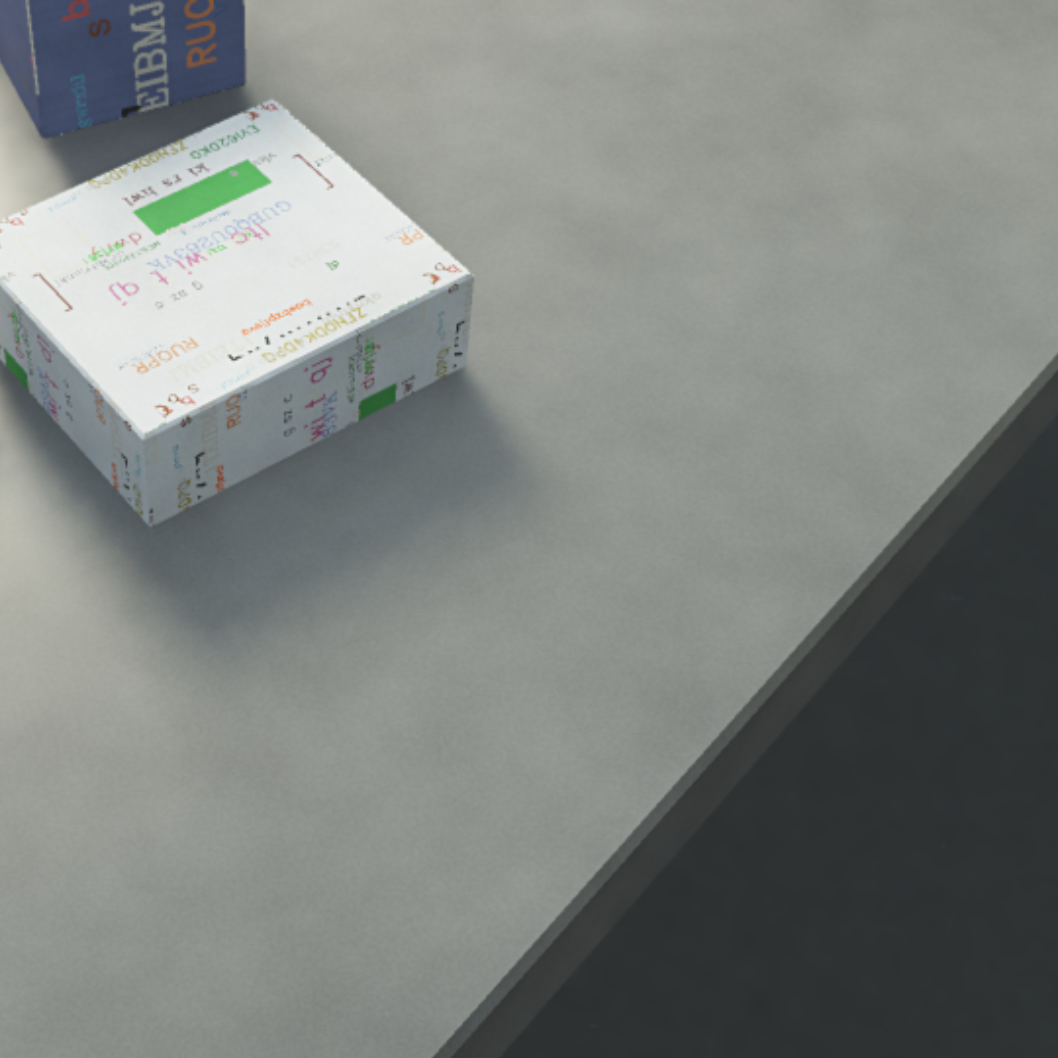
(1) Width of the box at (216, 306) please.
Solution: ~92 millimetres
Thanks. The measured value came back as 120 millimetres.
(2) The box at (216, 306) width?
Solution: 120 millimetres
